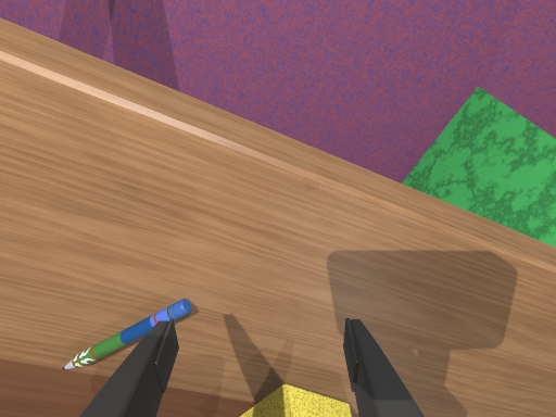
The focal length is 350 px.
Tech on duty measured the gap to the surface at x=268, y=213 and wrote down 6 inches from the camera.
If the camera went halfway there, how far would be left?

3 inches

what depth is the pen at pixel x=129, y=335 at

about 7.5 inches

